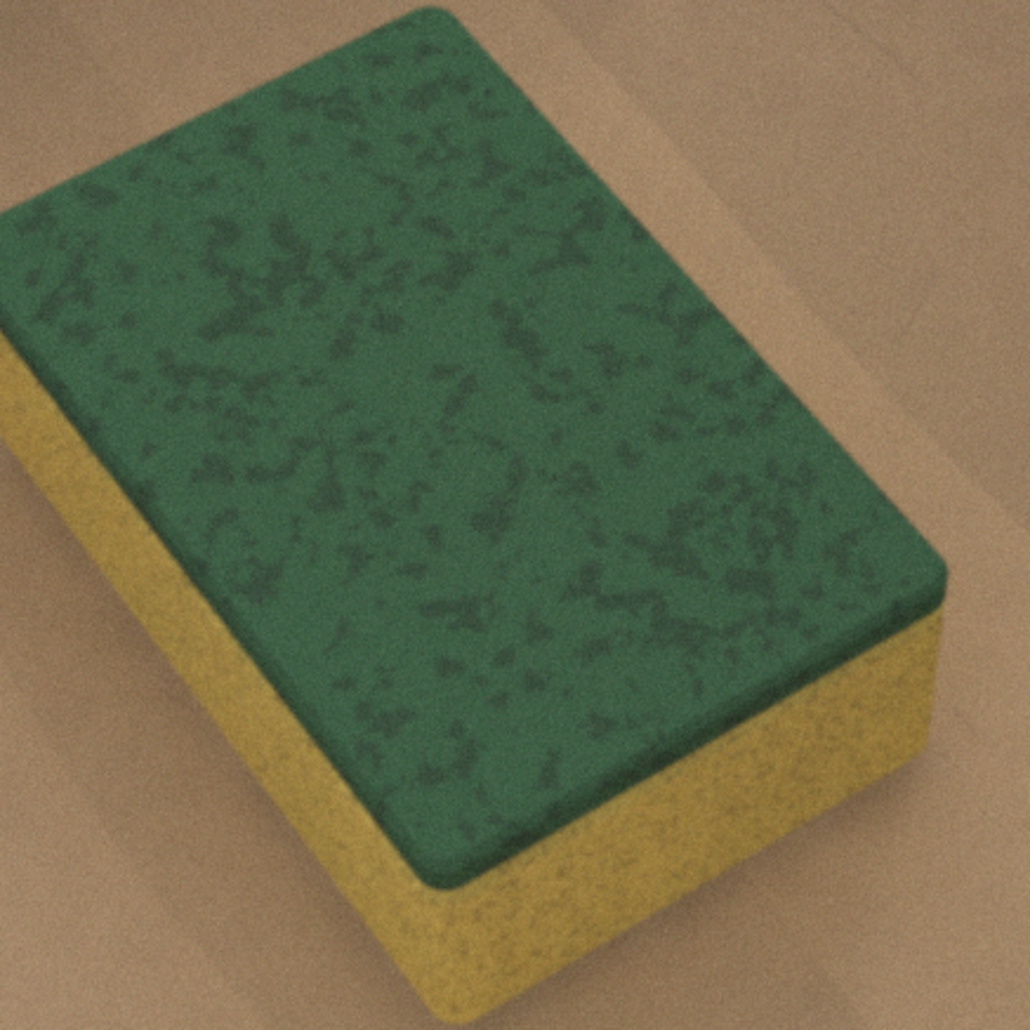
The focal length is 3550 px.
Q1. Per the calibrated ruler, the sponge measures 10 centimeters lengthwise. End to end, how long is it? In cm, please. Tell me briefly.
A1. 10 centimeters.

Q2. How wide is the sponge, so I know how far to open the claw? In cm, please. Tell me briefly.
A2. 6.8 centimeters

